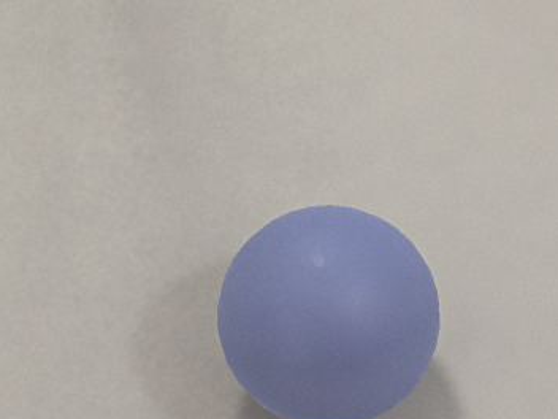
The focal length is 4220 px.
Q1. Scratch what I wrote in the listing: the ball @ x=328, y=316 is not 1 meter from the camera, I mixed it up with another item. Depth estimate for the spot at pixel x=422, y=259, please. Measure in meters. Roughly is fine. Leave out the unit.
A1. 1.3

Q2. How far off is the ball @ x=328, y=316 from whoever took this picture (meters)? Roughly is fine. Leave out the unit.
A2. 1.2

